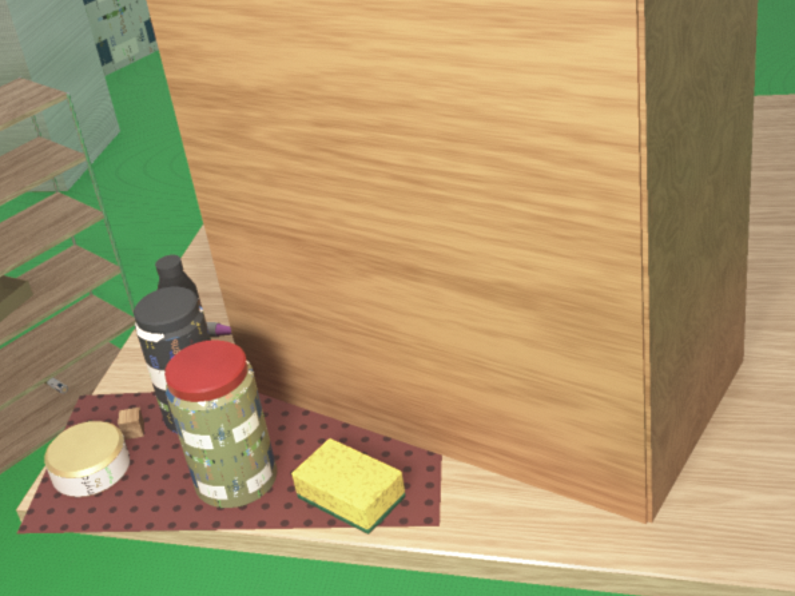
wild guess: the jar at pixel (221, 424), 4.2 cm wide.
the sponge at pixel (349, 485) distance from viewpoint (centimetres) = 102.2
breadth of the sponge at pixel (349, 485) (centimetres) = 6.6
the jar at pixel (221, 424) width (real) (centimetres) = 8.2
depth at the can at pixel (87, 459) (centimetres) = 112.6
